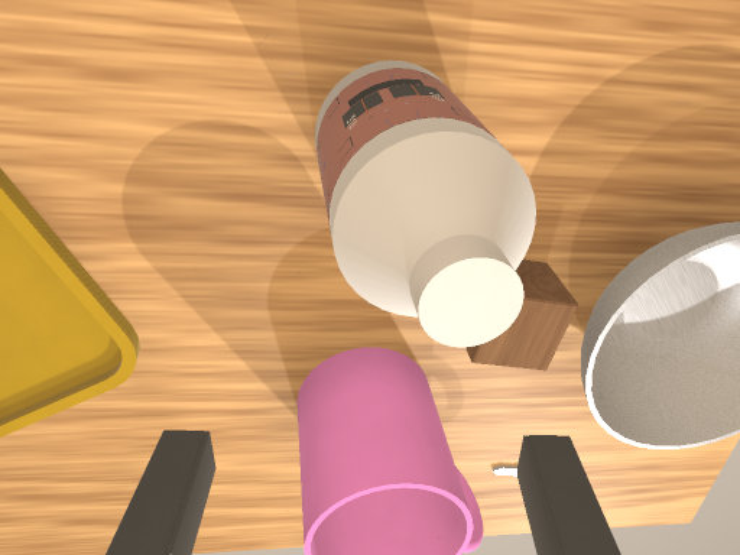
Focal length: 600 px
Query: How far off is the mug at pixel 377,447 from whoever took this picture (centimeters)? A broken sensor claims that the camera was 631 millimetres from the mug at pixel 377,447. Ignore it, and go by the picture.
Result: The camera is 28.8 centimeters from the mug at pixel 377,447.
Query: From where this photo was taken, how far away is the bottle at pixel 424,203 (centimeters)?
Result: Close to 17.8 centimeters.
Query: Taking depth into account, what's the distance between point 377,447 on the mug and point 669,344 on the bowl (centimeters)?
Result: 20.9 centimeters
